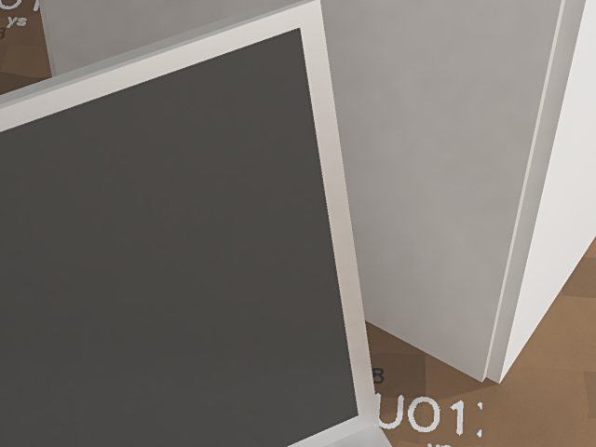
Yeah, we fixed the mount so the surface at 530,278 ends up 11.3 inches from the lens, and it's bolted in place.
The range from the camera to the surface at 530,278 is 11.3 inches.
